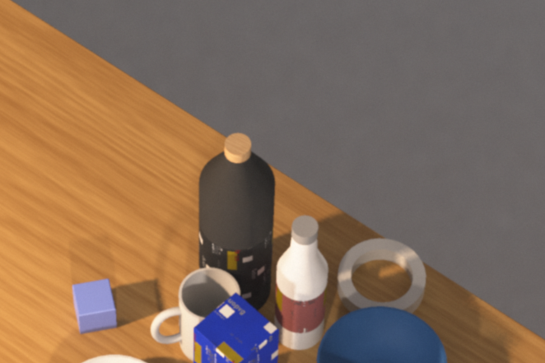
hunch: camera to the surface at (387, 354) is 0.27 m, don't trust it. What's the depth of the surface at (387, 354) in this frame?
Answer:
3.15 m from the camera.
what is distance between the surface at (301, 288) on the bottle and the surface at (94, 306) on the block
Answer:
0.27 m or so.
